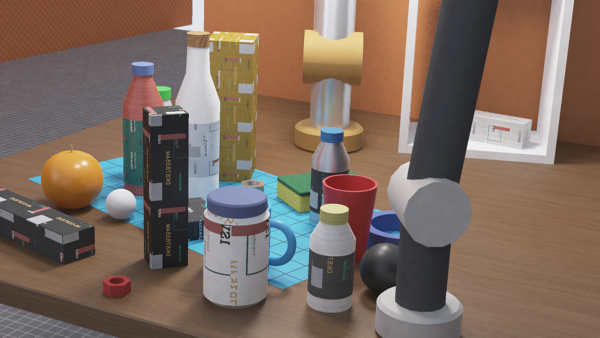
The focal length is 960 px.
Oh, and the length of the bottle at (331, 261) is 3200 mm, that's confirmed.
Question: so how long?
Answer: 3200 mm can't be right. It looks like about 115 mm.

